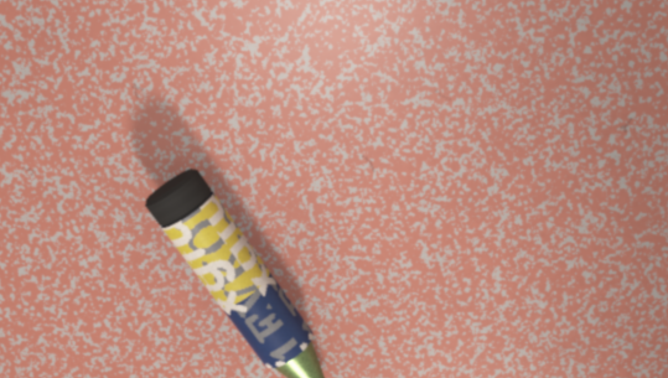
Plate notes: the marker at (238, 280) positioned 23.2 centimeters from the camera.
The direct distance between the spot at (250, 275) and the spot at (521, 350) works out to 9 centimeters.
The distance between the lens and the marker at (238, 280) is 23.2 centimeters.
